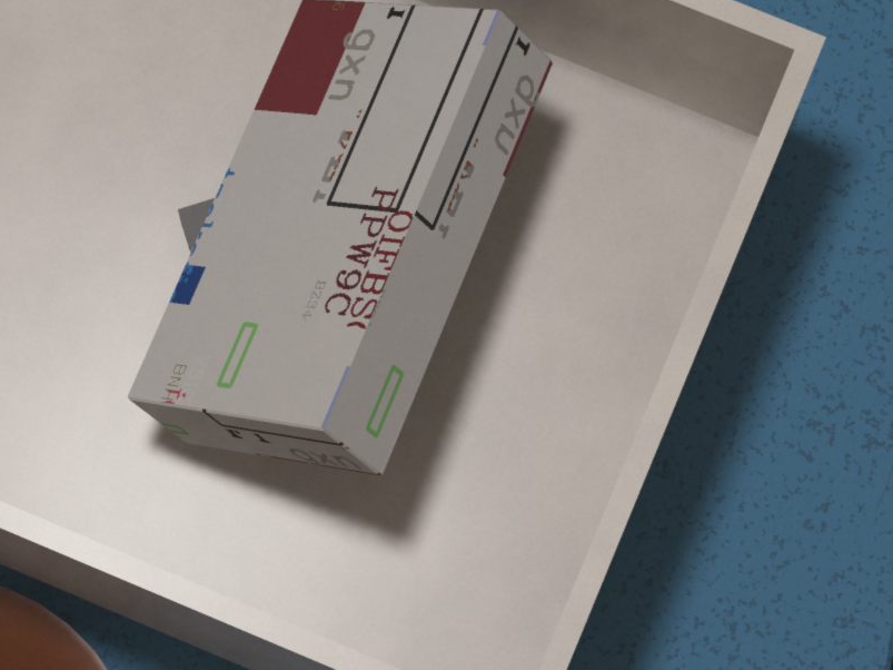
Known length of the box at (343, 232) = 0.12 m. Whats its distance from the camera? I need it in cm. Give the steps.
Real size ≈ 12.0 cm (given)
Endpoints: (248, 452), (432, 6)
Size in the image = √((432 − 248)² + (452 − 6)²) = 482 px
Focal length ≈ 3690 px
Depth = focal length × real size / size in the image = 3690 × 12.0 / 482 = 91.9 cm
